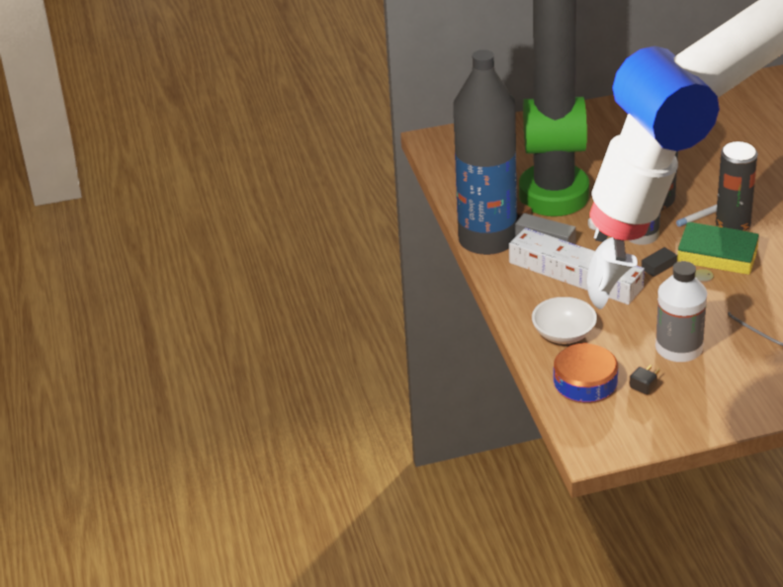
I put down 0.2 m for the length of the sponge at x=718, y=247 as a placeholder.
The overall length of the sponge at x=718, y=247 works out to 0.1 m.
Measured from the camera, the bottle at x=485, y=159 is 2.2 m away.
